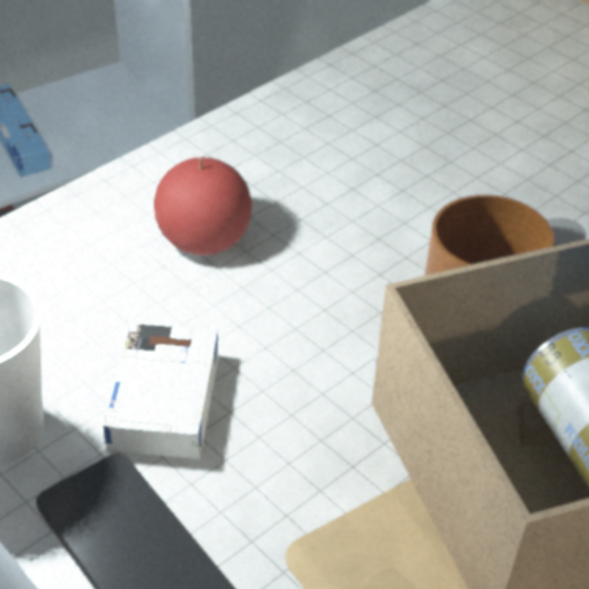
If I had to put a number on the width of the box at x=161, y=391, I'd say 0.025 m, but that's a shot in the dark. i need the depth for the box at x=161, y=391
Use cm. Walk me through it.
True span ≈ 7.1 cm
Edges: (114, 381), (209, 398)
Span in the image = √((209 - 114)² + (398 - 381)²) = 97 px
Focal length ≈ 1100 px
Depth = focal length · true span / span in the image = 1100 · 7.1 / 97 = 80.5 cm
